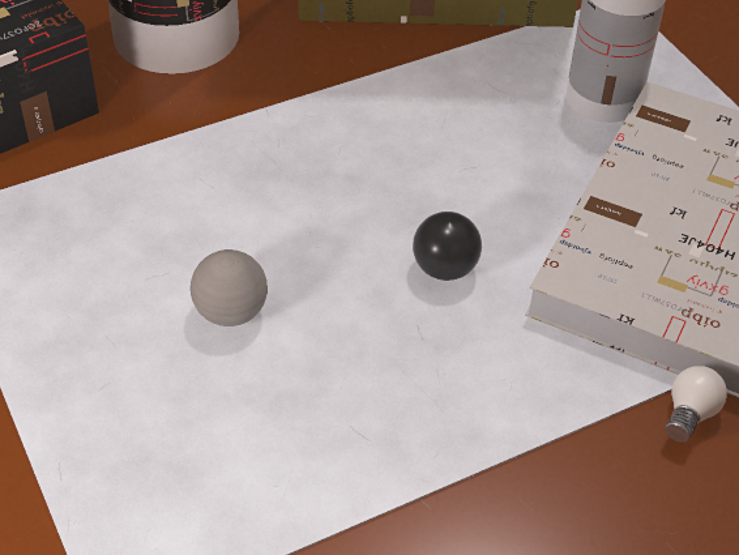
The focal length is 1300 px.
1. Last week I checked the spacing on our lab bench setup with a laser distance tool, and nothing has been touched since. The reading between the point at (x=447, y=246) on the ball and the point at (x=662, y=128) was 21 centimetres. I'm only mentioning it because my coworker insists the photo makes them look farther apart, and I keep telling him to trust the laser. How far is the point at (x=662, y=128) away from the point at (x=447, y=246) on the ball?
21 centimetres
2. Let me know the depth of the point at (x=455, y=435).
79.7 centimetres
